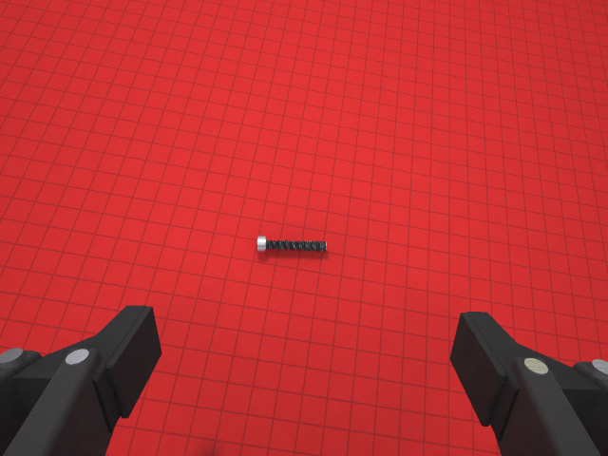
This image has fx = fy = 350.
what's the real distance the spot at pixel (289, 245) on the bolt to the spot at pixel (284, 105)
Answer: 9.4 centimetres.
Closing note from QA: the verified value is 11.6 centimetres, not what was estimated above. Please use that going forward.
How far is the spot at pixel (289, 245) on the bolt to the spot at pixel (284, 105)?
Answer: 11.6 centimetres.
